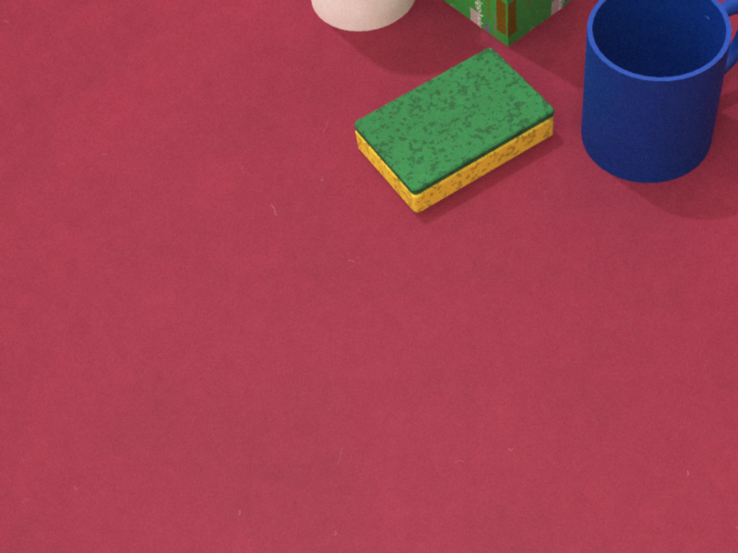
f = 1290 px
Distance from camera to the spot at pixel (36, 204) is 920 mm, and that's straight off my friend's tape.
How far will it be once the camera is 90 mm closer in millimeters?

830

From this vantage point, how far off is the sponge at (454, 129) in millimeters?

885

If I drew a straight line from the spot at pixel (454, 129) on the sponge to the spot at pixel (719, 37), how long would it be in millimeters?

183

